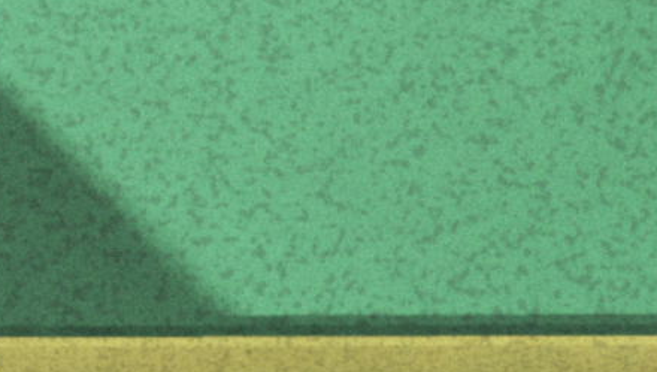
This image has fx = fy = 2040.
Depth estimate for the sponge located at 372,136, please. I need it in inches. about 11 inches
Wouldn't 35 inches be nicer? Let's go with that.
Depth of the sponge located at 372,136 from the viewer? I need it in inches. about 11 inches
